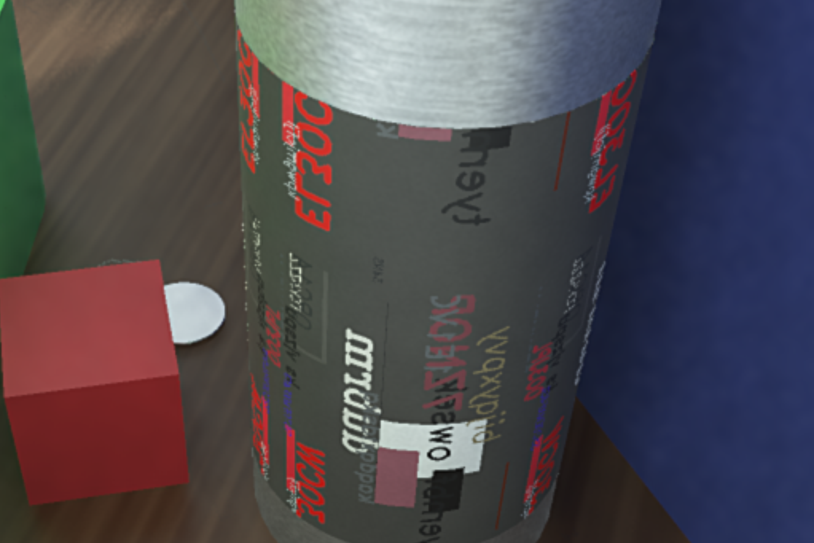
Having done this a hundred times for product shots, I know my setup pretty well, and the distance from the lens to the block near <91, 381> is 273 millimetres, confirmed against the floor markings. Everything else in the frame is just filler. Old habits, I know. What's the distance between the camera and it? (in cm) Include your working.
Depth: about 27.3 cm (given)
There's nothing to calculate: the depth is 27.3 cm.
